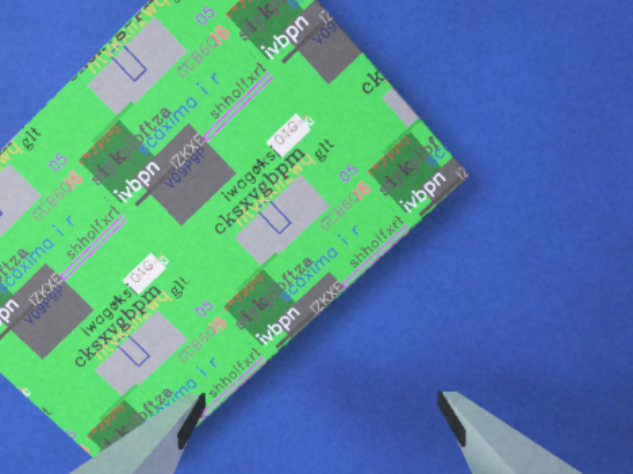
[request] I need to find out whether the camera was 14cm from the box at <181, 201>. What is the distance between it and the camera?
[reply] It's about 15.6cm away.
